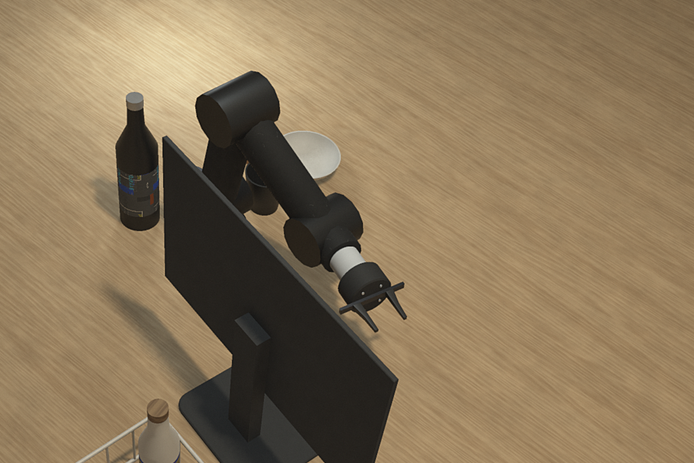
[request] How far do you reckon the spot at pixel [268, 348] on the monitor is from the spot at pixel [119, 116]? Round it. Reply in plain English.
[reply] The Euclidean distance from the spot at pixel [268, 348] on the monitor to the spot at pixel [119, 116] measures 0.9 m.
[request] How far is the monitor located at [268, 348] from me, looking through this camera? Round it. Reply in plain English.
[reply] The monitor located at [268, 348] is at a depth of 1.4 m.
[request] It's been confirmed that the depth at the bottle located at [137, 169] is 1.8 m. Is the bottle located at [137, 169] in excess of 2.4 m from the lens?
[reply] no
